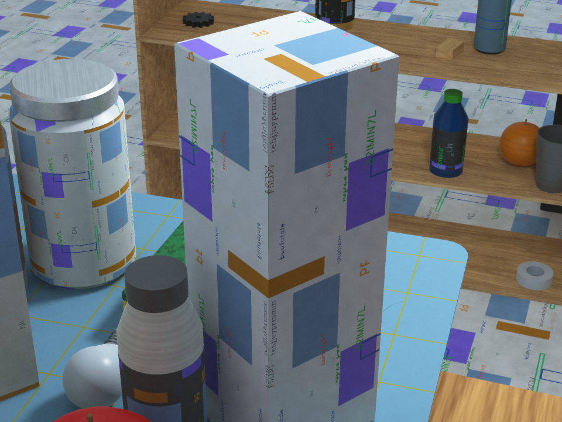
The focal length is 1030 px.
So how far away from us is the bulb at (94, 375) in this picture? It's 555 millimetres away.
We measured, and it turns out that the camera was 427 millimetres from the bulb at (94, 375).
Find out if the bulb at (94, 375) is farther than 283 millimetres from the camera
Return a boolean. True
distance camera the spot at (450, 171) 1322 millimetres.
